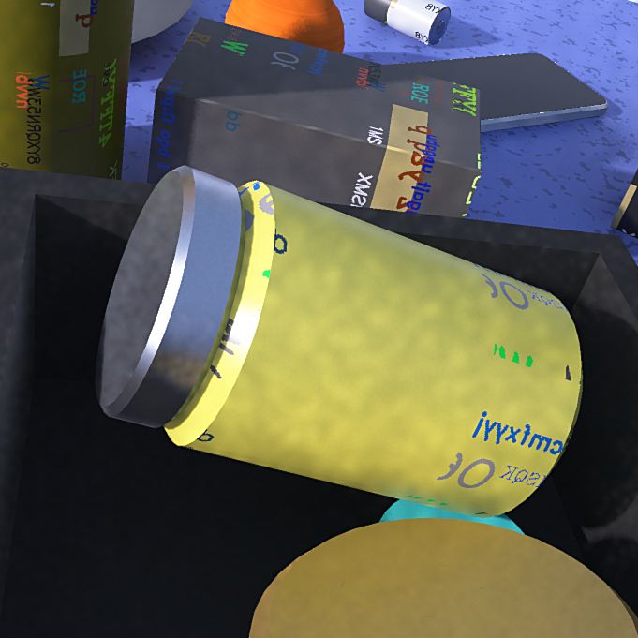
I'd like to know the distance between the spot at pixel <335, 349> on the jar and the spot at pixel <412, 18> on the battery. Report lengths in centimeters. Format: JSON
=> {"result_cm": 43.3}
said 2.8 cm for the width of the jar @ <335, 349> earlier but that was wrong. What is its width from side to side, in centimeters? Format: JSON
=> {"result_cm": 6.4}
